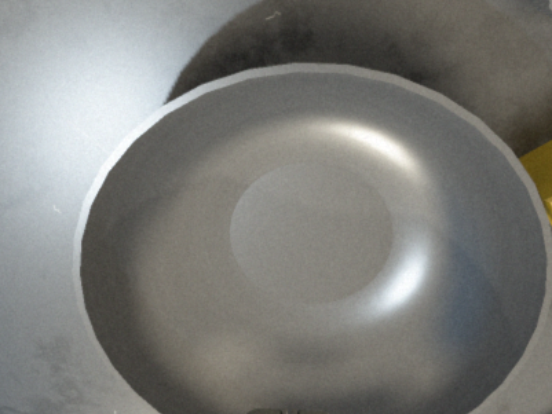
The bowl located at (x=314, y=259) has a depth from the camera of 12.3 in.
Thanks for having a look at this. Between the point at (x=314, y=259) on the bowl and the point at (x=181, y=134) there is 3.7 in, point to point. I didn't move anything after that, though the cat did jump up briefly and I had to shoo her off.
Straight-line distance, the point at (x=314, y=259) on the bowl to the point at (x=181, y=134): 3.7 in.
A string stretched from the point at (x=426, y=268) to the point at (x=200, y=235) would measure 4.3 in.
